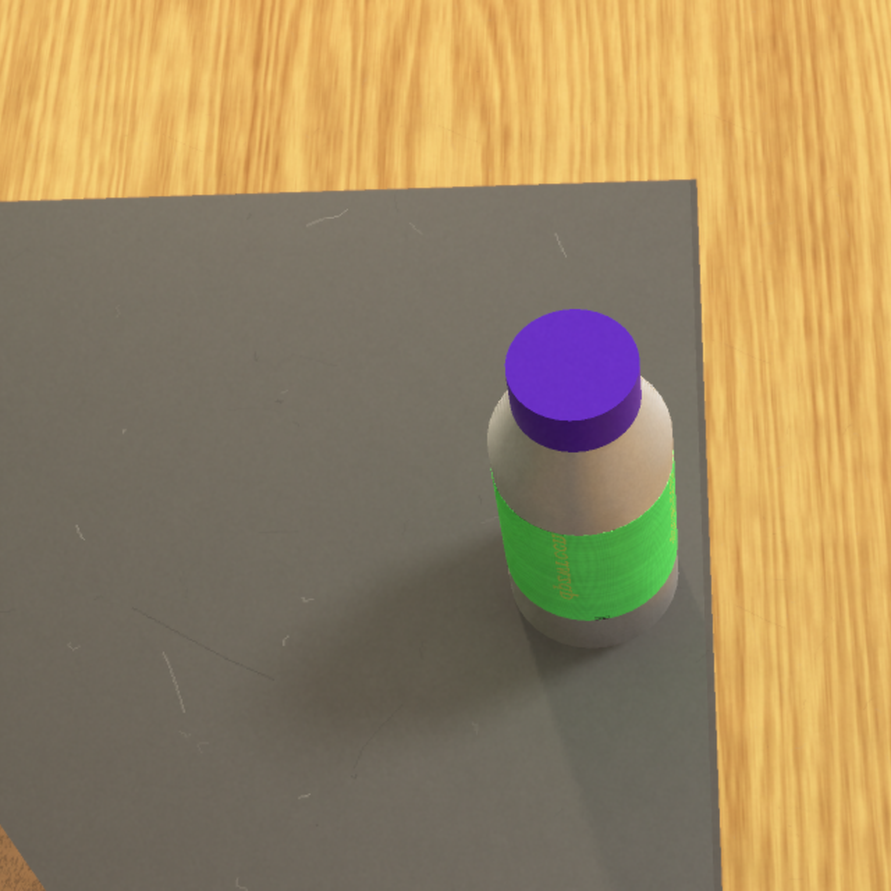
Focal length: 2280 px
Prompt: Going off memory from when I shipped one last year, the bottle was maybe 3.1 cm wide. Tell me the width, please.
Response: Approximately 4.2 cm.

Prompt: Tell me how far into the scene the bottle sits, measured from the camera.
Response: Approximately 51.3 cm.

